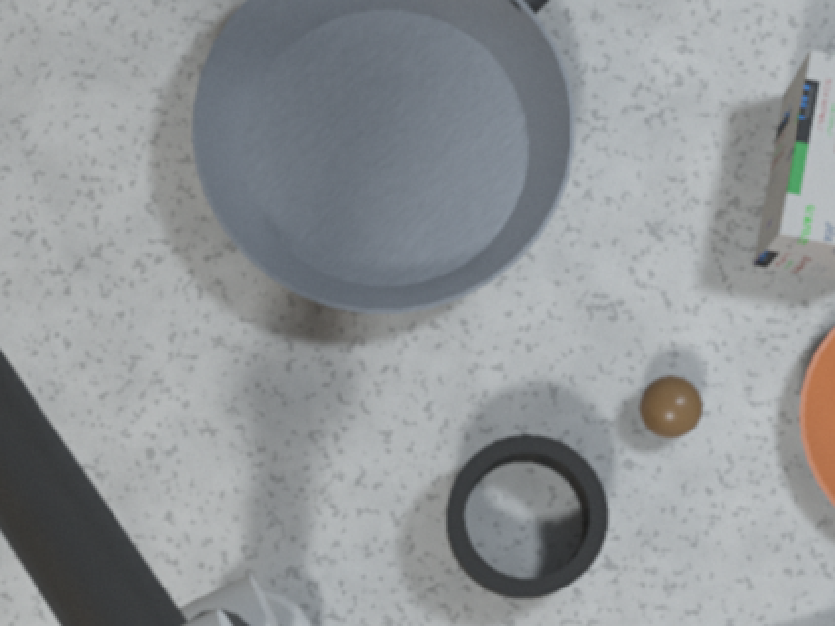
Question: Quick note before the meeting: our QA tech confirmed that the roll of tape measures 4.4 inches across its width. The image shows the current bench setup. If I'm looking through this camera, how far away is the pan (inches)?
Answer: About 46 inches

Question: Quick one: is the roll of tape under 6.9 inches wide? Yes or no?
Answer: Yes

